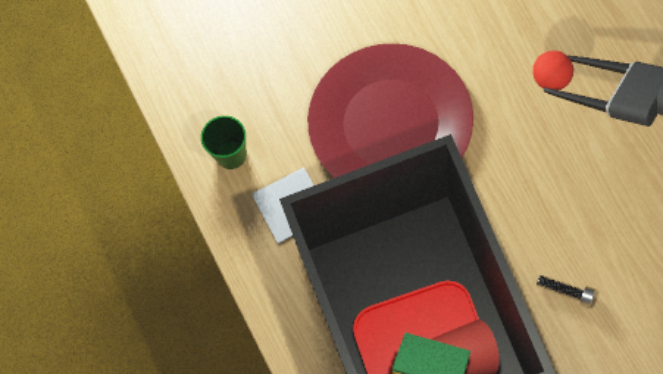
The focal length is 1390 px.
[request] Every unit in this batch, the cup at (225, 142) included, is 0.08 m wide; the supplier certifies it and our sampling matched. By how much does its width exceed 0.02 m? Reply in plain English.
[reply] It works out to 0.06 m.
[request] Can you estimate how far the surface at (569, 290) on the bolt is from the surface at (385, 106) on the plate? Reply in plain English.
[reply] 0.42 m
